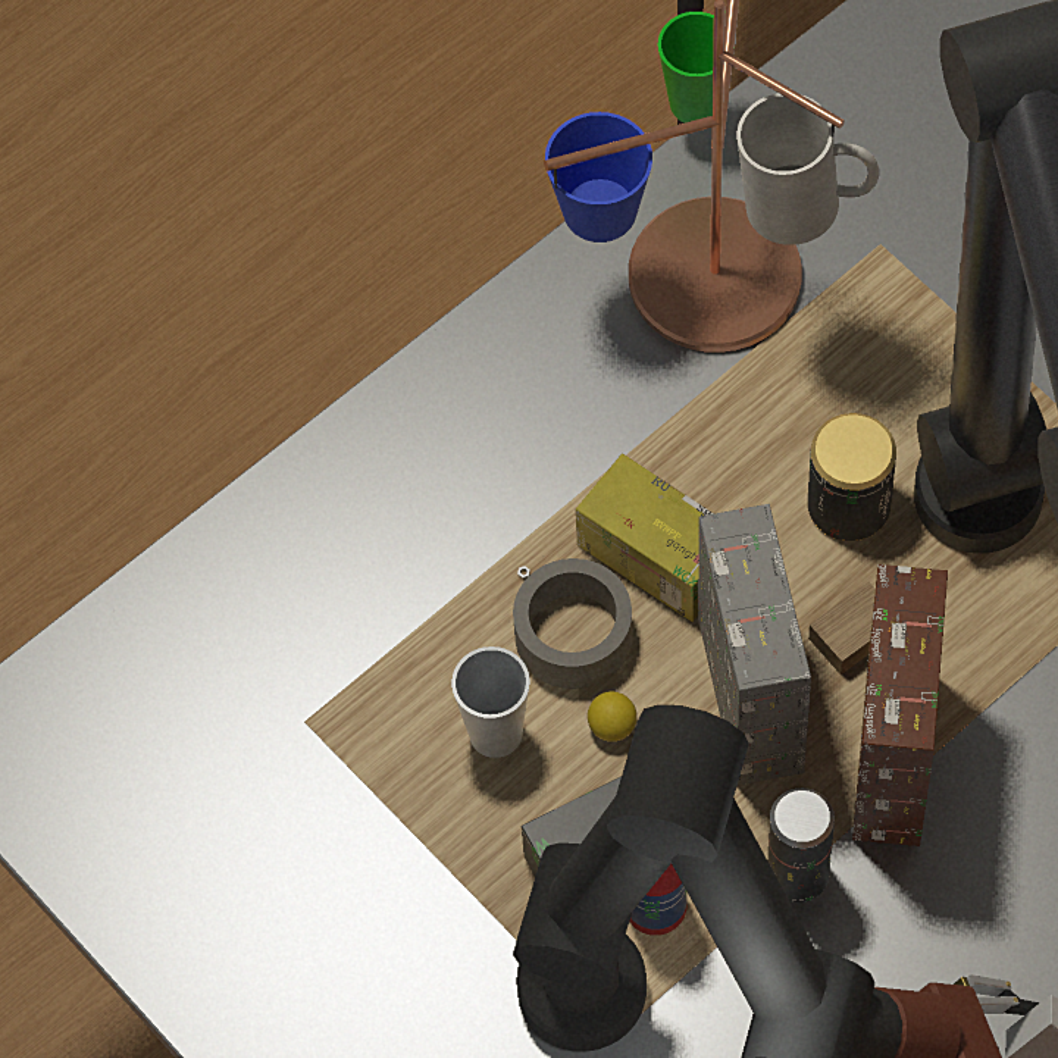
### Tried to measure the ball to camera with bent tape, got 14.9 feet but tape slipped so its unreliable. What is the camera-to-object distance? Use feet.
Estimated at 11.5 feet.

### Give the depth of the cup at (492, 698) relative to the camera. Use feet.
The depth is 11.6 feet.

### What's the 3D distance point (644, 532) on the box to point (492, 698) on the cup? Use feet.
About 0.6 feet.

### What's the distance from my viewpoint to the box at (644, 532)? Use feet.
Estimated at 11.6 feet.

